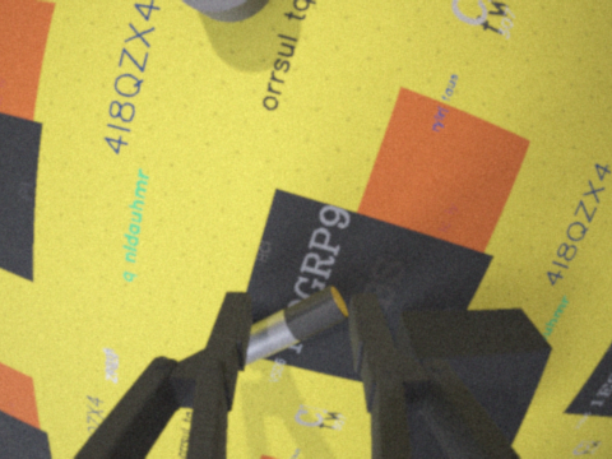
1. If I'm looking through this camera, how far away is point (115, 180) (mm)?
150 millimeters
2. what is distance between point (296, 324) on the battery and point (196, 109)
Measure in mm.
87 millimeters
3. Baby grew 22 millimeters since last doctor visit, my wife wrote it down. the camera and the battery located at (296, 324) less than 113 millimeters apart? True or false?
False
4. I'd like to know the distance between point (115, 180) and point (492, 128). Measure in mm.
145 millimeters
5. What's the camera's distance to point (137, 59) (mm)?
133 millimeters
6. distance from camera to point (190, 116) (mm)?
141 millimeters
